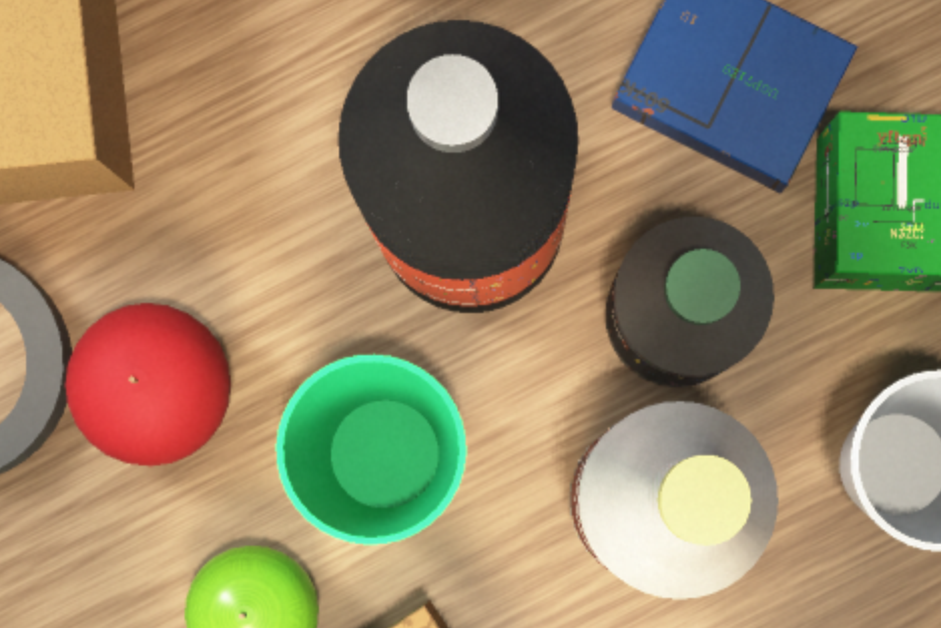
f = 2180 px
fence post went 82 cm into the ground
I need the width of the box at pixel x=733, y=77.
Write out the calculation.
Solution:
Distance from the camera ≈ 100.2 cm
Edges: (646, 33), (819, 119)
Size in pixels = √((819 − 646)² + (119 − 33)²) = 193 px
Physical size = distance from the camera × size in pixels ÷ focal length = 100.2 × 193 ÷ 2180 = 8.9 cm
